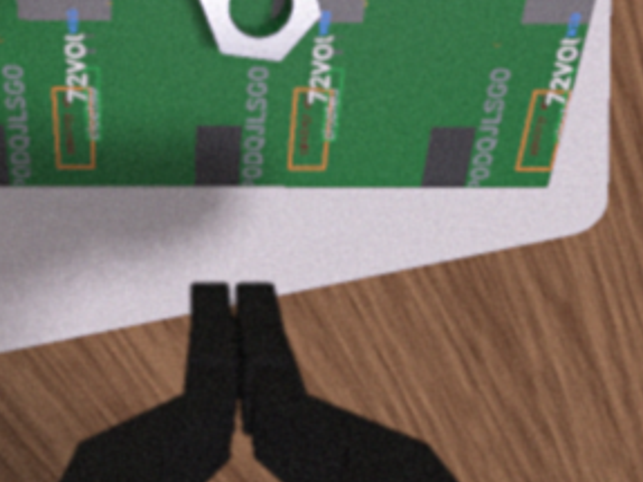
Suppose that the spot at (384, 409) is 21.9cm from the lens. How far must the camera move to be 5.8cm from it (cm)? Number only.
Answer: 16.1
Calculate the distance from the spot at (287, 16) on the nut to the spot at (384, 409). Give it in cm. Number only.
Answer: 13.4
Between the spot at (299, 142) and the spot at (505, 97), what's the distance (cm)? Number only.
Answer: 4.6
